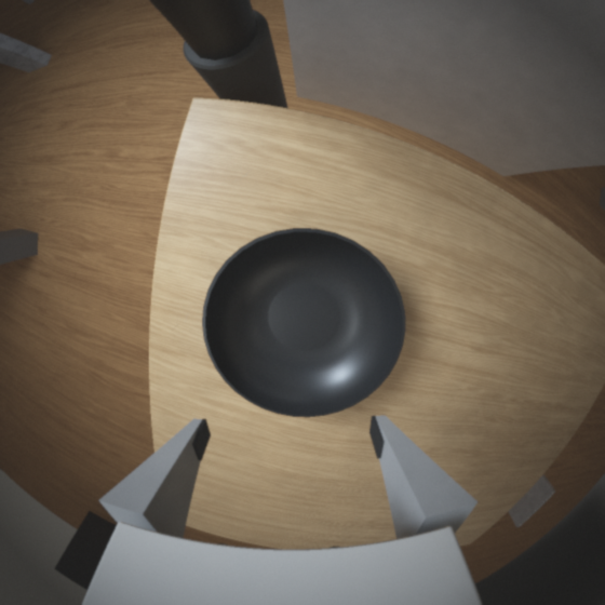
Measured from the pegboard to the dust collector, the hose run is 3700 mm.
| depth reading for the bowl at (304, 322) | 273 mm |
